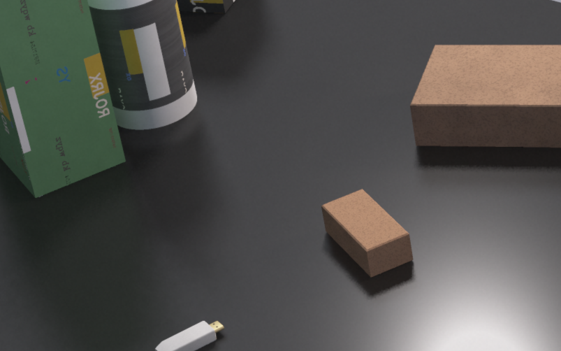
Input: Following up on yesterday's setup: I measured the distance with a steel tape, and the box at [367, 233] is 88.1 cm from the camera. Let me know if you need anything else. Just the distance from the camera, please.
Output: 88.1 cm
